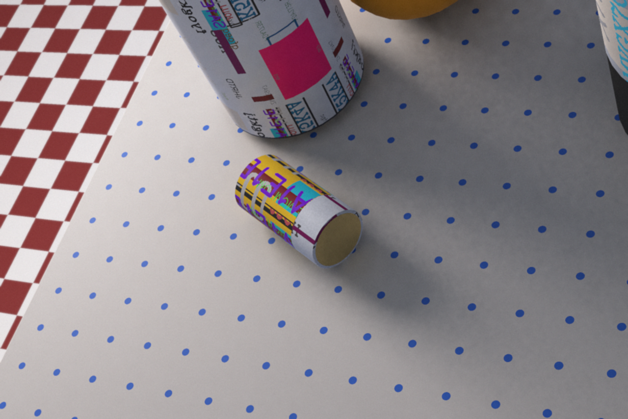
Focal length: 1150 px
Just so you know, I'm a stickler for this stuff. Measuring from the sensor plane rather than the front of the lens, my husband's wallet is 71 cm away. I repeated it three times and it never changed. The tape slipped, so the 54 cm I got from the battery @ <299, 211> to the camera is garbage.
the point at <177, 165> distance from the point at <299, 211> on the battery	9 cm
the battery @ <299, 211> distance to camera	45 cm
